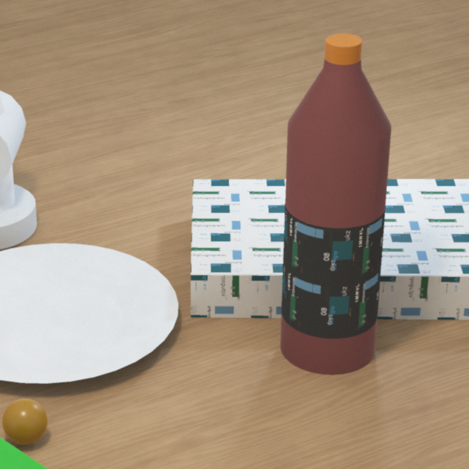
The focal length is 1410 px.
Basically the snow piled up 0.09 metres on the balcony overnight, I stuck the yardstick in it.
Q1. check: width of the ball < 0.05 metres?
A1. Yes.

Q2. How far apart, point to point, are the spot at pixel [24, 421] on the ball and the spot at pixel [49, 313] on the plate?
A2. 0.21 metres.

